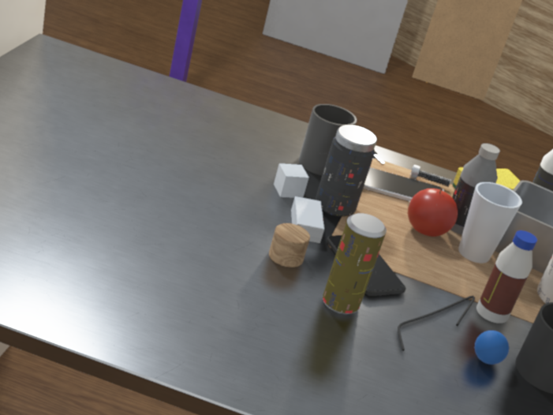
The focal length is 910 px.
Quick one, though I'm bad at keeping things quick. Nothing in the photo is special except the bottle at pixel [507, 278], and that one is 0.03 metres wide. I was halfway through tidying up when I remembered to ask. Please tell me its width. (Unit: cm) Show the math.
True span ≈ 3.0 cm (from the question)
No estimate is needed, so the answer is 3.0 cm.
